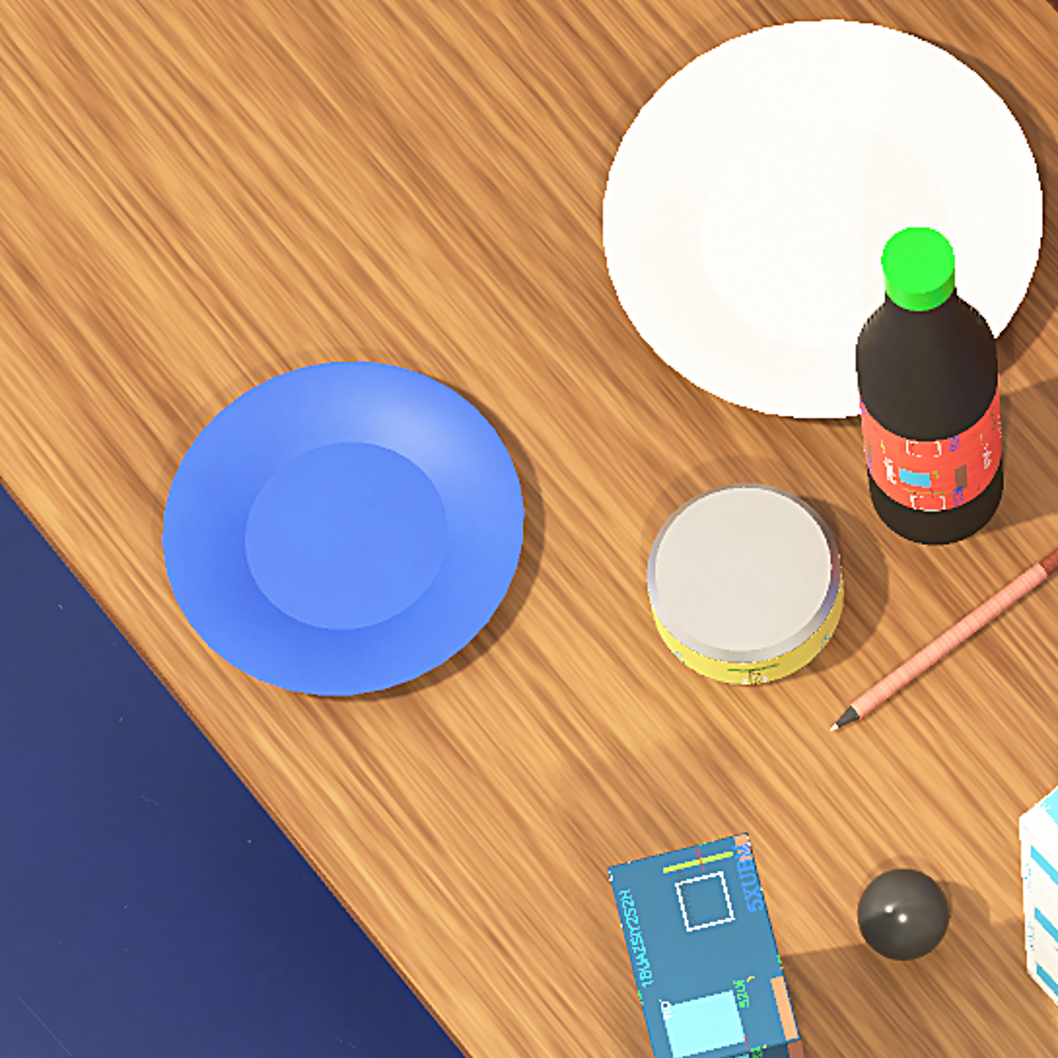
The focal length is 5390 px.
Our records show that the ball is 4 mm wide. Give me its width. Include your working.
4 mm can't be right, so I'll go by the picture.
Distance ≈ 230.0 cm
Edge pixels: (858, 914), (948, 914)
Span in the image = 948 - 858 = 90 px
Actual span = distance · span in the image / focal length = 230.0 · 90 / 5390 = 3.8 cm
